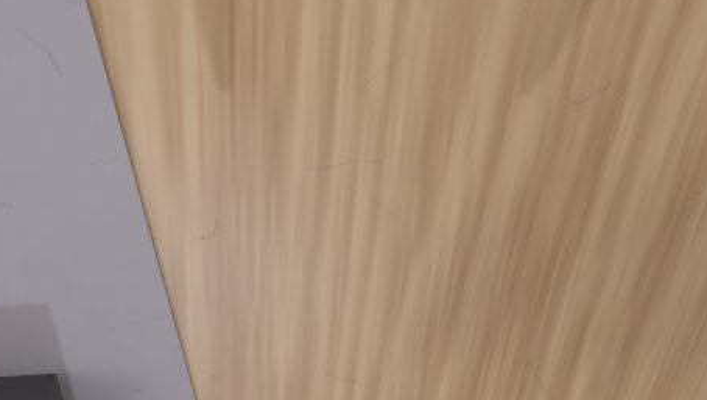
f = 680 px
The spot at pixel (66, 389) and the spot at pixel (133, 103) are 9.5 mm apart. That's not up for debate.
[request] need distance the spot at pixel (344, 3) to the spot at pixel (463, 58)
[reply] About 3.2 centimetres, straight-line.
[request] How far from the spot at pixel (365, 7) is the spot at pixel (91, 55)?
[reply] About 6.4 centimetres apart.
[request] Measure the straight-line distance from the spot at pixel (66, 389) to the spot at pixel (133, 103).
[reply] I think there's been a mix-up: it looks like 9.5 centimetres, not 9.5 mm.
